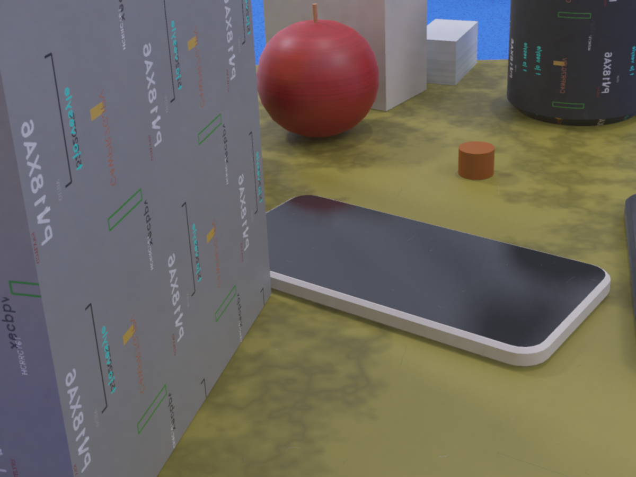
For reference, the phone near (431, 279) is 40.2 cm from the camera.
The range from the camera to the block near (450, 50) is 65 cm.
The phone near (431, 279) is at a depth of 40.2 cm.
